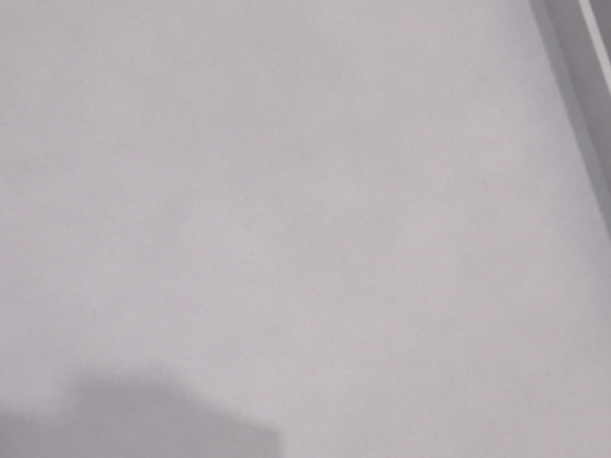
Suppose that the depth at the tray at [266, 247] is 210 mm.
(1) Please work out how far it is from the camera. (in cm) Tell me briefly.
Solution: I'll go with the given 21 cm.
